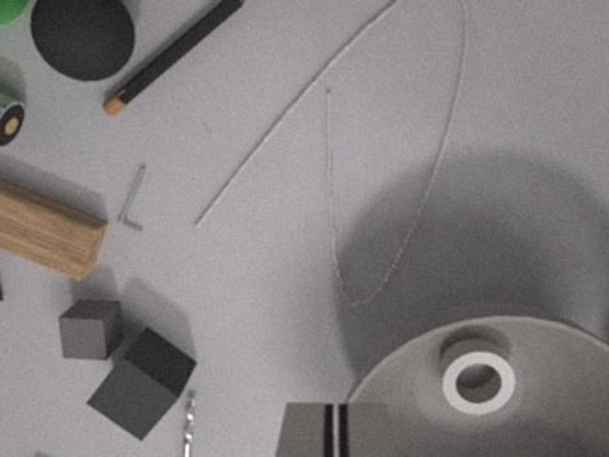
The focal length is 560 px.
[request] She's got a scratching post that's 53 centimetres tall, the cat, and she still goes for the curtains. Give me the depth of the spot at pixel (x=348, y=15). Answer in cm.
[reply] Its depth is about 34.8 centimetres.
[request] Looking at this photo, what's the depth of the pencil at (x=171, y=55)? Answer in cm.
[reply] Somewhere near 35.5 centimetres.
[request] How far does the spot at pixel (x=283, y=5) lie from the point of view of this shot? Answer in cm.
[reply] 35 centimetres, roughly.
